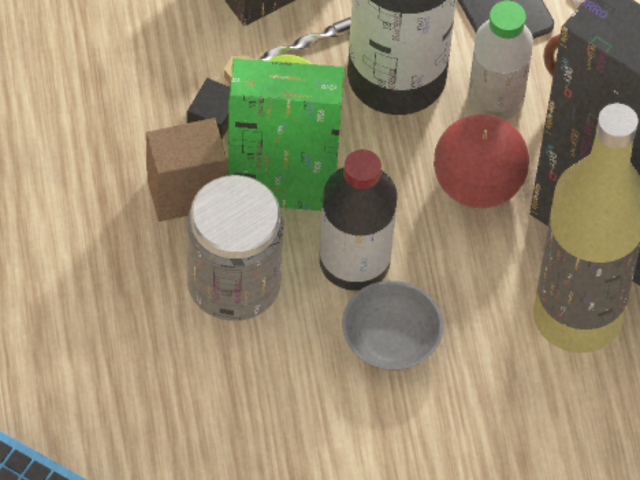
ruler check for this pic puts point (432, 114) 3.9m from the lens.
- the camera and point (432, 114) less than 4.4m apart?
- yes
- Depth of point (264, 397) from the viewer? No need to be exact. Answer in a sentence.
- The depth is 3.7m.
